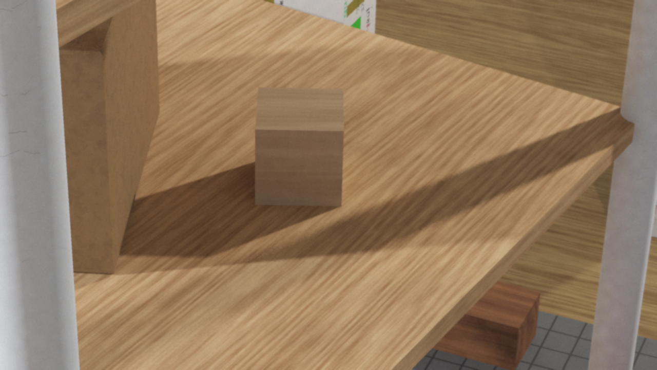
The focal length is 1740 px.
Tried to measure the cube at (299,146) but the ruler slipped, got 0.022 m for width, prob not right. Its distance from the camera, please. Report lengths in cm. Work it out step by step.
Actual size ≈ 3.0 cm
Opposite edges: (255, 145), (343, 147)
Size in pixels = √((343 − 255)² + (147 − 145)²) = 88 px
Depth = focal length × actual size / size in pixels = 1740 × 3.0 / 88 = 59.3 cm
